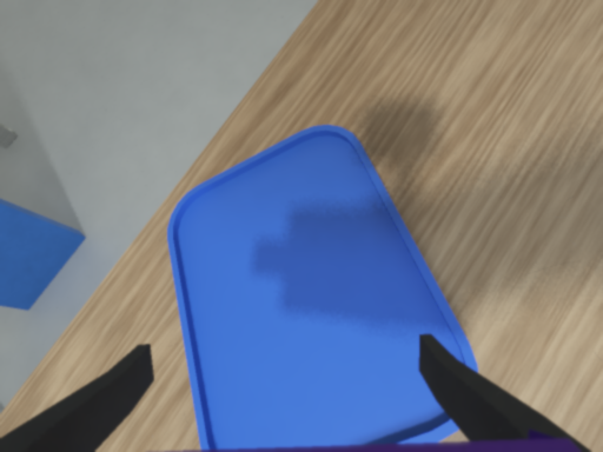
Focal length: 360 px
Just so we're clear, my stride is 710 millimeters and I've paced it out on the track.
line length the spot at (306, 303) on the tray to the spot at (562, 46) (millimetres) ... 249
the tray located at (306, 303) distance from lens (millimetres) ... 235
